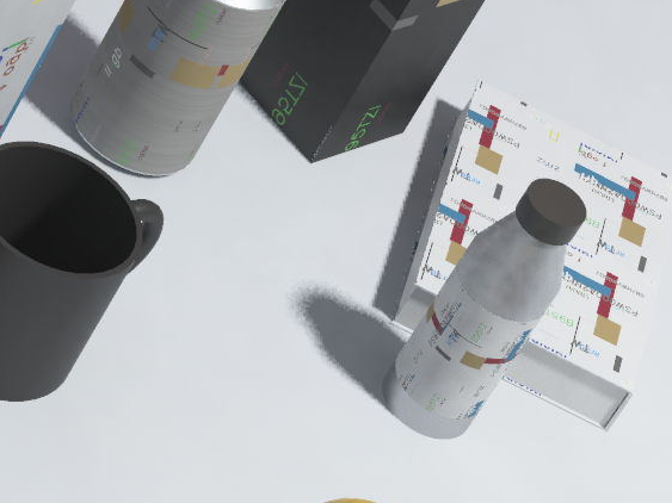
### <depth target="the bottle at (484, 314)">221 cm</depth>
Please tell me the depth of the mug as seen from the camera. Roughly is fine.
210 cm

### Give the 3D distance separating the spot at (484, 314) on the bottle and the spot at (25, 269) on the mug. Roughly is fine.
23 cm

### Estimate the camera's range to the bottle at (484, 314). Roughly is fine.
221 cm

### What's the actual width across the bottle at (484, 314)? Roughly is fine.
5 cm

